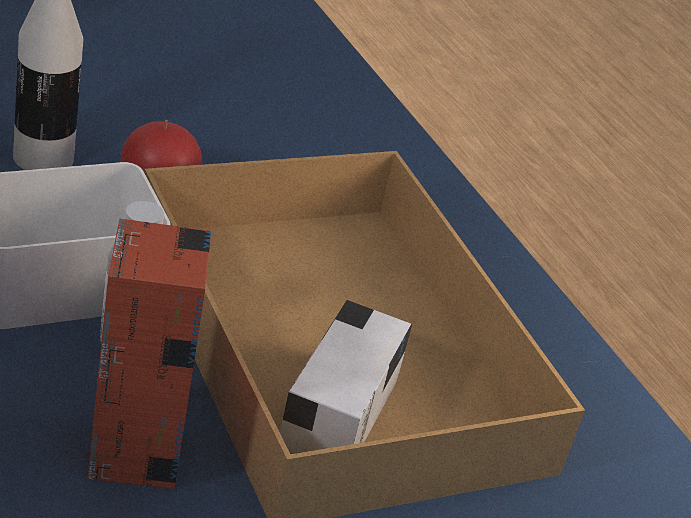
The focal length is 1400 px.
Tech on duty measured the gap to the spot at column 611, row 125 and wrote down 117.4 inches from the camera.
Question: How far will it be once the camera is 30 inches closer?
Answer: 87.4 inches.

